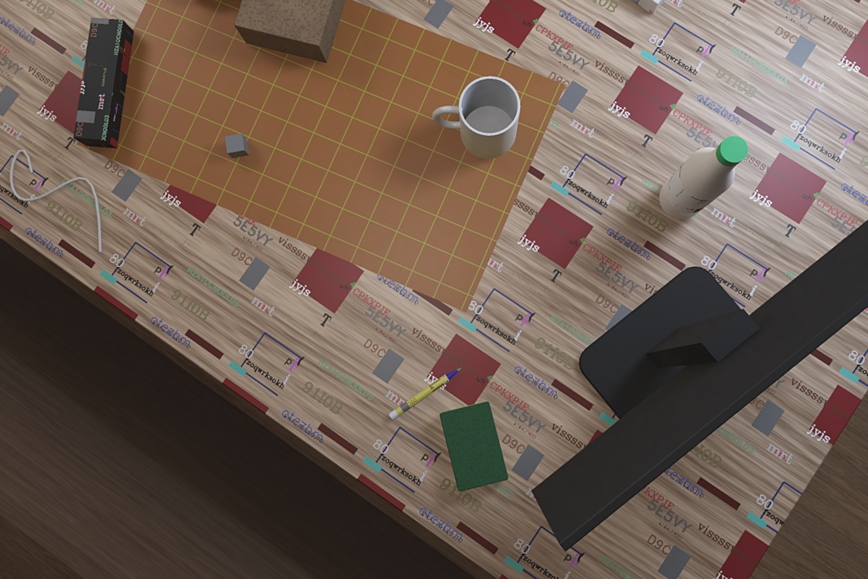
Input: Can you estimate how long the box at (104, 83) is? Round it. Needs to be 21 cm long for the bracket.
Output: 18 cm
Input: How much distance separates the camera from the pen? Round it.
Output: 109 cm
